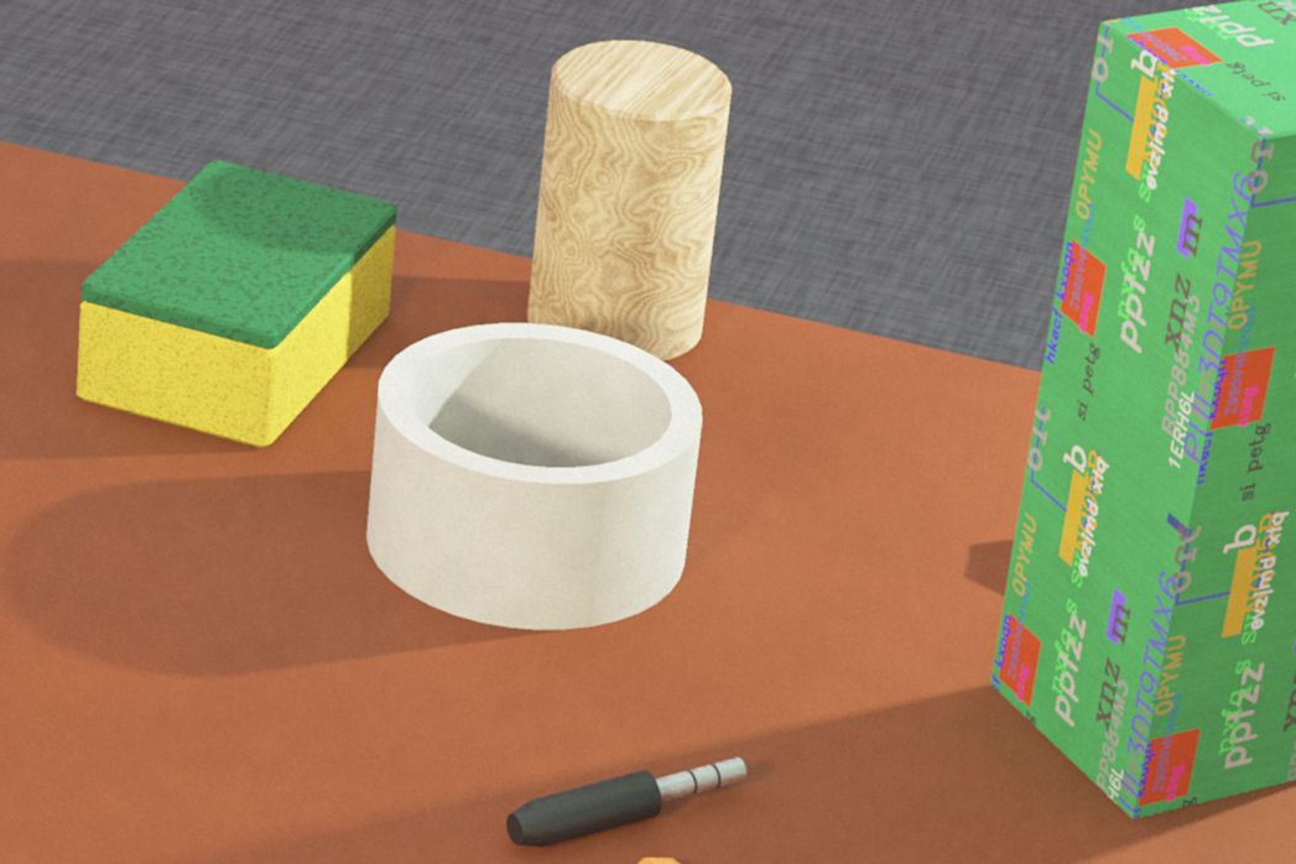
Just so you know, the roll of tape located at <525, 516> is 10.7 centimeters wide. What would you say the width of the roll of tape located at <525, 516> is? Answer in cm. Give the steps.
Physical size ≈ 10.7 cm (from the question)
No estimate is needed, so the answer is 10.7 cm.
